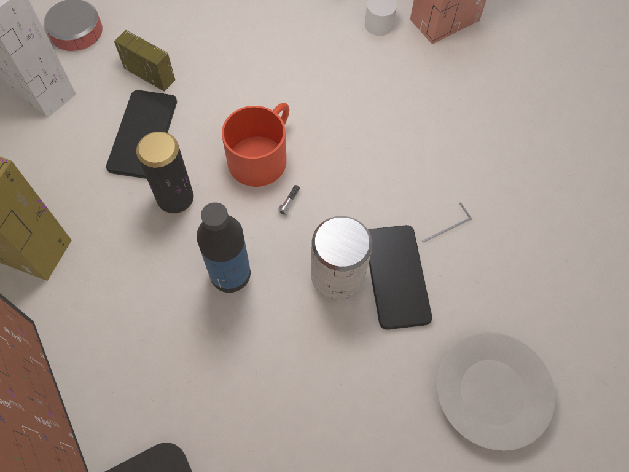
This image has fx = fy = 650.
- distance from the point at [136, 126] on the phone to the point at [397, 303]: 47 centimetres
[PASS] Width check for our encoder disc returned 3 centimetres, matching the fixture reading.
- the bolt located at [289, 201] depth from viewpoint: 93 centimetres
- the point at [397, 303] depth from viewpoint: 87 centimetres
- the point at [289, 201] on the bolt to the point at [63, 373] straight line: 37 centimetres
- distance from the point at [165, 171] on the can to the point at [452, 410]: 46 centimetres
